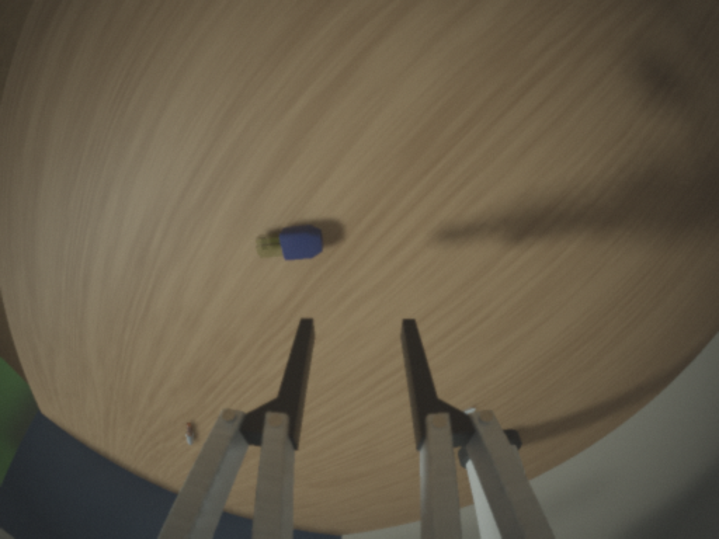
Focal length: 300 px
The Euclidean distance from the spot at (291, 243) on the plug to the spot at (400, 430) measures 244 millimetres.
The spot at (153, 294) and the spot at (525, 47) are 290 millimetres apart.
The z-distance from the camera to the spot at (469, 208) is 159 millimetres.
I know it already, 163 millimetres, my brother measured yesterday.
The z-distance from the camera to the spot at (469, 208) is 163 millimetres.
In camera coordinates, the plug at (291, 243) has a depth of 157 millimetres.
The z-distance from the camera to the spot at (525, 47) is 111 millimetres.
